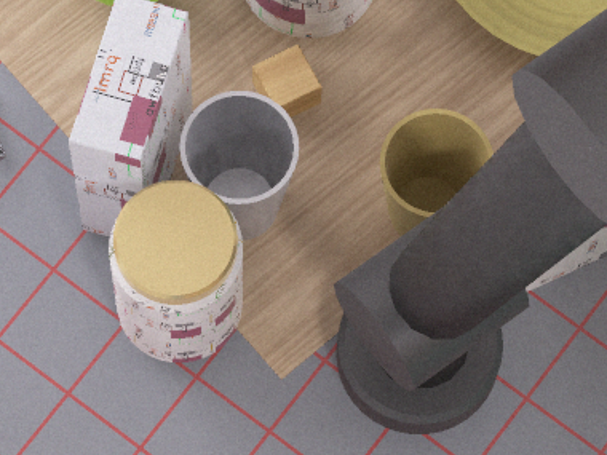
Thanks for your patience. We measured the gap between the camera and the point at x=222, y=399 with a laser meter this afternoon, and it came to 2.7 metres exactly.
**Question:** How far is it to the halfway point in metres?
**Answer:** 1.35

